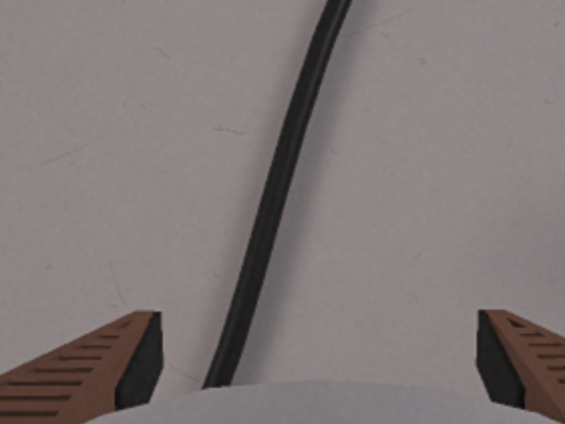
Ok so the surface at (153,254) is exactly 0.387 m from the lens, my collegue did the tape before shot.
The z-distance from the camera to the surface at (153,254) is 0.387 m.
